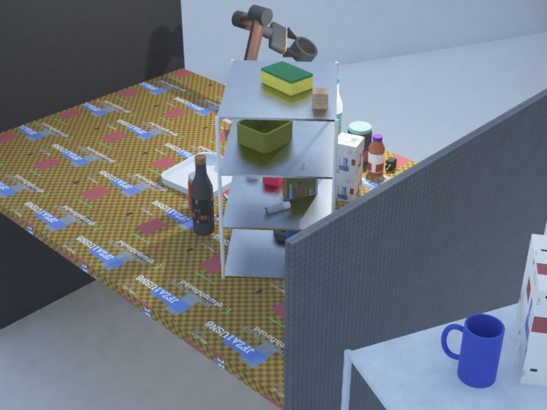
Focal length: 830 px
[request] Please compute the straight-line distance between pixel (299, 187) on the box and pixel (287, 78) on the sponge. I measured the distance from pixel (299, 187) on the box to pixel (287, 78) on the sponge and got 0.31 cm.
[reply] About 0.31 m, going by the photo. Is 0.31 cm a typo?
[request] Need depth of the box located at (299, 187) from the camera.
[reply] 2.13 m
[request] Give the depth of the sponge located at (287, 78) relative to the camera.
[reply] 1.97 m
